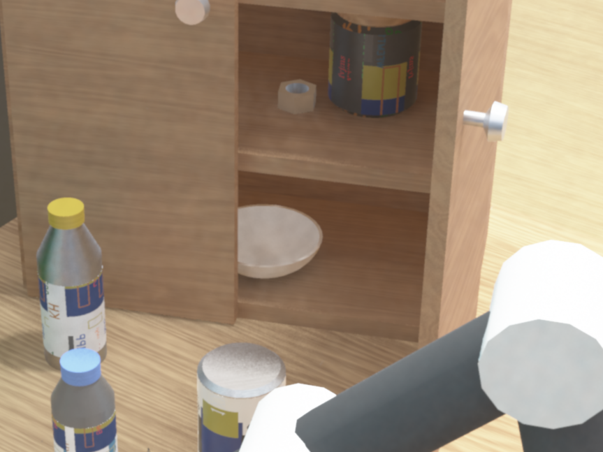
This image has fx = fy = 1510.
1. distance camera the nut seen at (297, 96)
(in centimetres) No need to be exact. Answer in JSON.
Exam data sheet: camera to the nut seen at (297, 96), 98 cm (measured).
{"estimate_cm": 98}
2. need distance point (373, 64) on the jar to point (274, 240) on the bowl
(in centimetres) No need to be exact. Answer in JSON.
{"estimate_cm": 16}
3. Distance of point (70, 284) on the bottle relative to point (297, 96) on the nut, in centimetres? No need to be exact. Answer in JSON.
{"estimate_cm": 19}
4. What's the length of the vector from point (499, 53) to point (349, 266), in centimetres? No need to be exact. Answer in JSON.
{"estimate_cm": 24}
